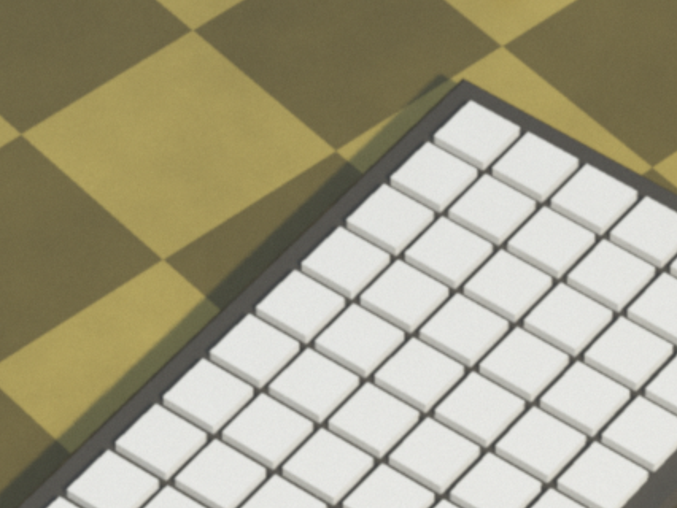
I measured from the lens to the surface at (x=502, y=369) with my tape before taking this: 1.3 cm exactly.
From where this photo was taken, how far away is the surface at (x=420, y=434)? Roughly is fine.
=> The camera is 1.3 meters from the surface at (x=420, y=434).
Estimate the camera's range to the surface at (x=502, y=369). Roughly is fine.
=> That 1.3 cm doesn't fit this picture. I'd estimate 1.3 meters.
